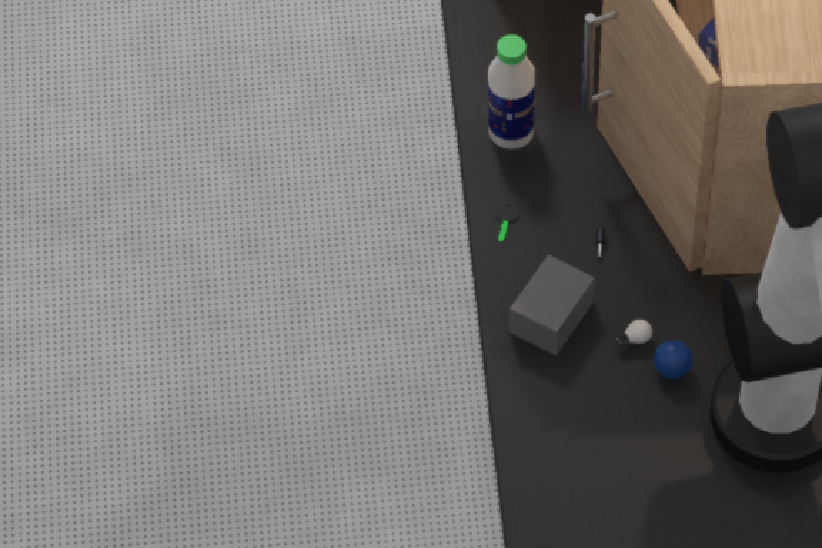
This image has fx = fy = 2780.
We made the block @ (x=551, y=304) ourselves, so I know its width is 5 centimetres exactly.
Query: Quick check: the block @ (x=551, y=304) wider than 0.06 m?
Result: No.
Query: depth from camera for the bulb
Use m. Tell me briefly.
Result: That's 2.21 m.
